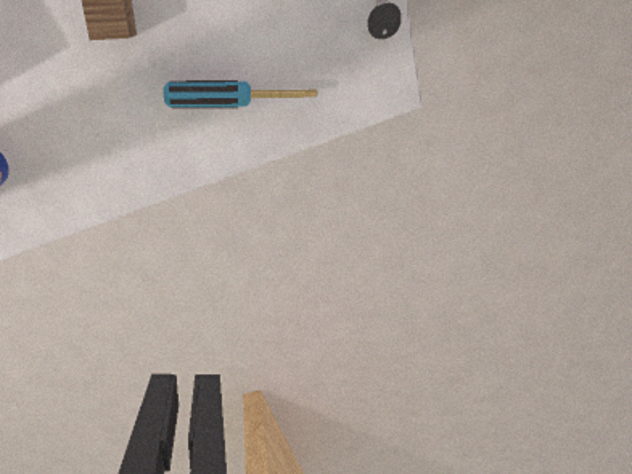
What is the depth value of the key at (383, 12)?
Approximately 32.2 cm
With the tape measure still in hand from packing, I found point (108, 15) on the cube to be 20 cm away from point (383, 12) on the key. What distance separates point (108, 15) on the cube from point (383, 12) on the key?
20 cm
